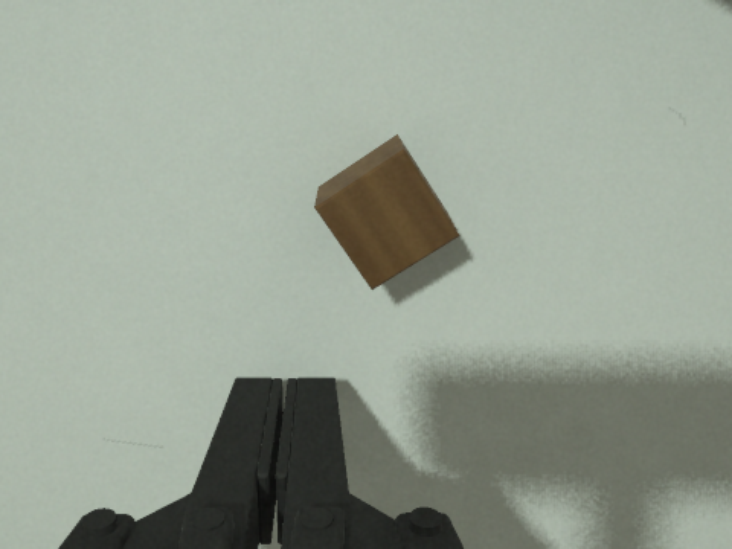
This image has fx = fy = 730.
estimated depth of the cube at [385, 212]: 5 in.
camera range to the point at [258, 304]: 6 in.
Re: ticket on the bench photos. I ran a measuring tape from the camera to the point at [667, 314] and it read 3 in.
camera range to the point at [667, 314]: 3 in.
